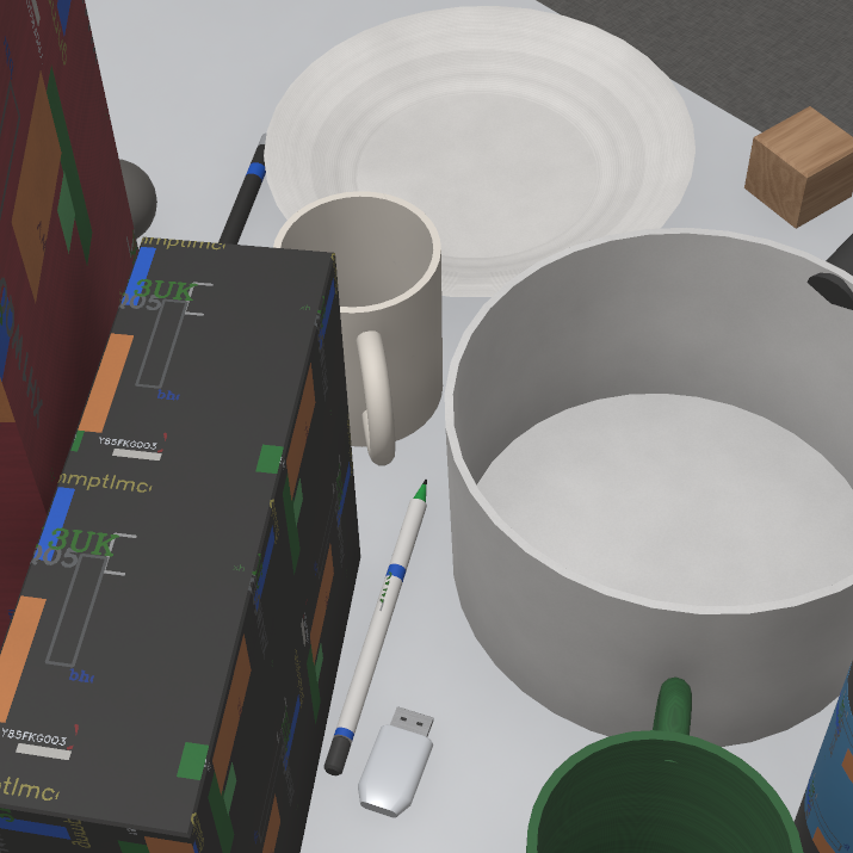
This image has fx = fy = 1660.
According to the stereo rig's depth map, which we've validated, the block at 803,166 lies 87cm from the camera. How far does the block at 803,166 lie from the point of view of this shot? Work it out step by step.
Distance from the camera ≈ 87.0 cm (given)
No estimate is needed, so the answer is 87.0 cm.
